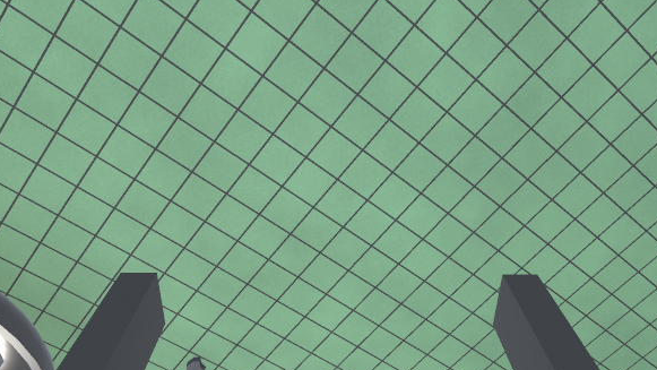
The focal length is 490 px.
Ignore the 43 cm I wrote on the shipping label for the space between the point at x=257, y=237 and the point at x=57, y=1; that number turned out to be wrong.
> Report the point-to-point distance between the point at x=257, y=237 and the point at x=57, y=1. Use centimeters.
10.3
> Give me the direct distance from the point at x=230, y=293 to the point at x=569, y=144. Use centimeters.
14.6
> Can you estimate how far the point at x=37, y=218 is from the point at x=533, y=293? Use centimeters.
17.2
